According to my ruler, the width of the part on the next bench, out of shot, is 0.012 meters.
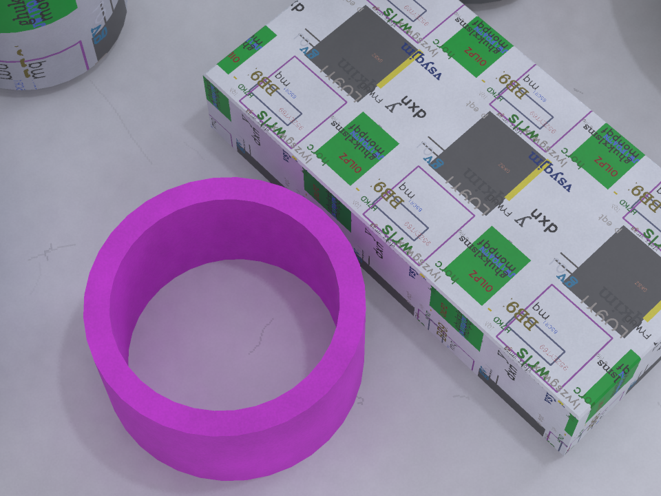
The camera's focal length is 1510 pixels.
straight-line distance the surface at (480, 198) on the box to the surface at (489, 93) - 0.04 meters.
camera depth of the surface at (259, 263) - 0.56 meters.
